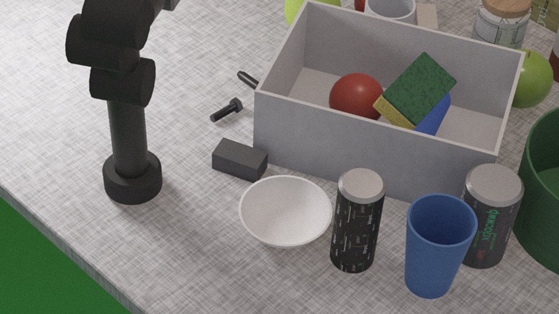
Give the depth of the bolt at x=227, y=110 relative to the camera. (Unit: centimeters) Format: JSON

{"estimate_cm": 133.9}

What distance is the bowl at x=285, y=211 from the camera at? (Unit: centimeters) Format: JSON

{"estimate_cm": 123}

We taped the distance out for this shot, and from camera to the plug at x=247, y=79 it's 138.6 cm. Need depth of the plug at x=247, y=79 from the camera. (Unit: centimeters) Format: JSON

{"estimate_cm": 138.6}

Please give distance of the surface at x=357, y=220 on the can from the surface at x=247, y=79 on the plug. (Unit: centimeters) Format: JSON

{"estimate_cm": 36.3}

